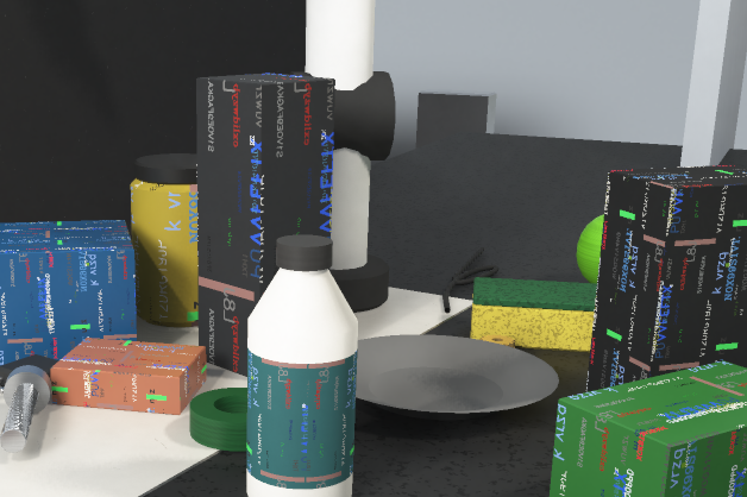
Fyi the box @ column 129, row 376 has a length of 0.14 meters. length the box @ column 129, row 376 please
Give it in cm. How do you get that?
Actual size: about 14.0 cm (from the question)
So the length is 14.0 cm.
